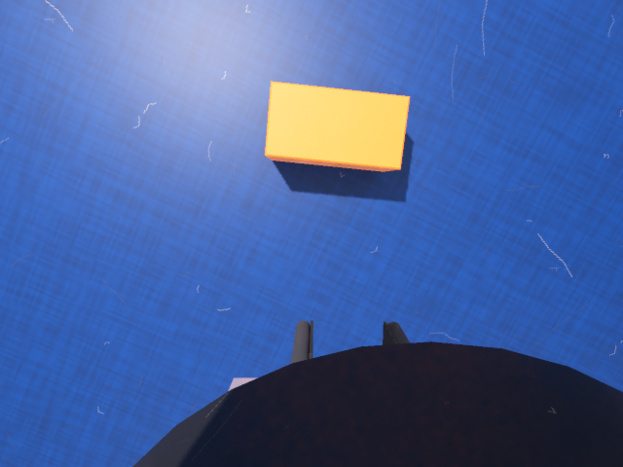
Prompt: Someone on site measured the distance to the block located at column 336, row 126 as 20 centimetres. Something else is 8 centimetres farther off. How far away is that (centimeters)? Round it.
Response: 28 centimetres

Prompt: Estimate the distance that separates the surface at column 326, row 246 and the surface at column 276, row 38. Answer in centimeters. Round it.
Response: 14 centimetres

